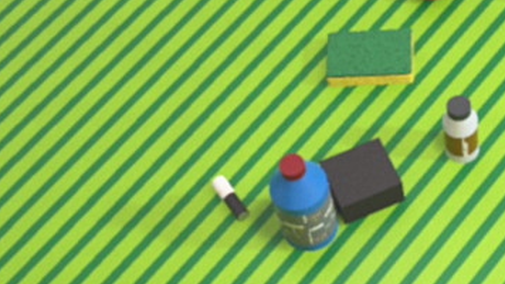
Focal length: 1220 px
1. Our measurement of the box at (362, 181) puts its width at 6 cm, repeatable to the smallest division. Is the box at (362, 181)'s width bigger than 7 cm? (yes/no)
no
